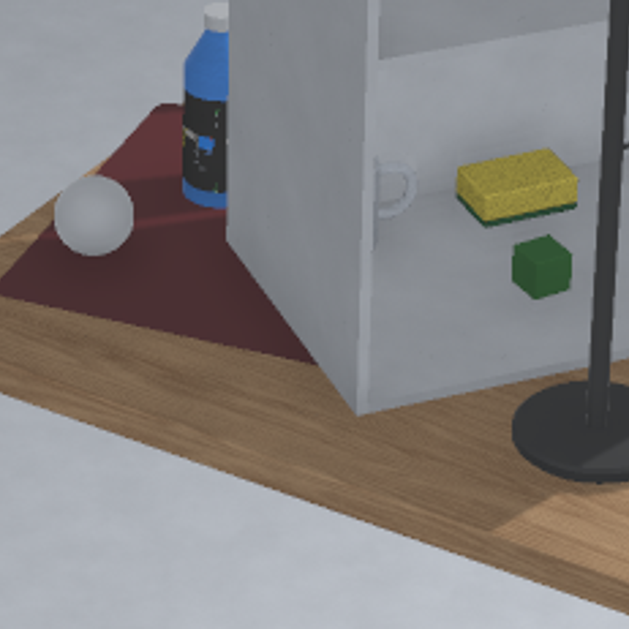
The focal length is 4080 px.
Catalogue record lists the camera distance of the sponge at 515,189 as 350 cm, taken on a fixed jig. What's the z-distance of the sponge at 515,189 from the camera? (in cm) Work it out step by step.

Distance from the camera = 350.0 cm (from the question)
Answer: 350.0 cm
